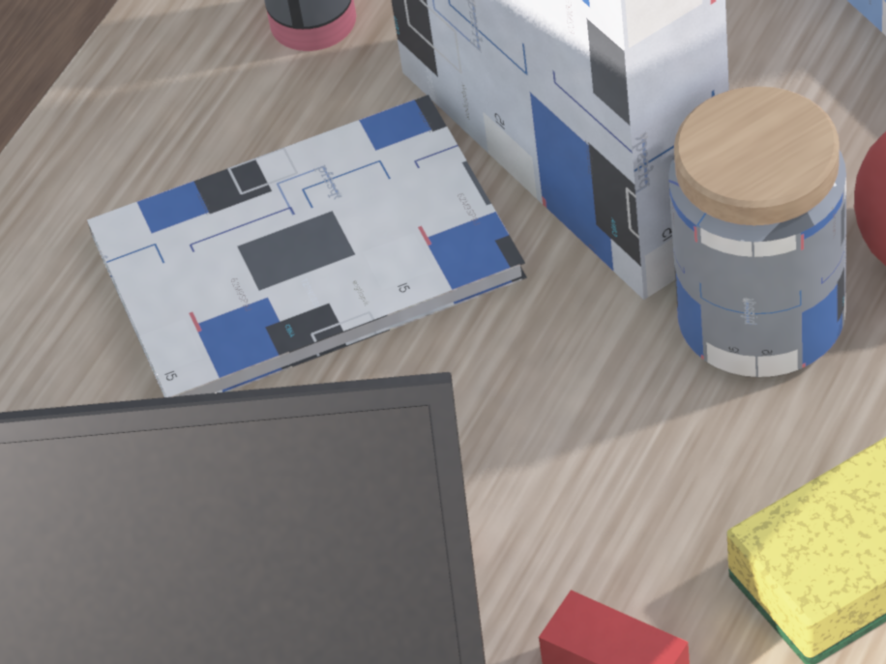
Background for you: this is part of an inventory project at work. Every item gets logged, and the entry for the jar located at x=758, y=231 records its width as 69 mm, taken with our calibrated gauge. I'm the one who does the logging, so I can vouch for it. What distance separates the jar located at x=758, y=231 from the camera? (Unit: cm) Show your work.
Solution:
Actual span ≈ 6.9 cm, as given
Edge pixels: (672, 231), (845, 231)
Span in pixels = 845 − 672 = 173 px
Focal length ≈ 2990 px
Depth = focal length × actual span / span in pixels = 2990 × 6.9 / 173 = 119.3 cm
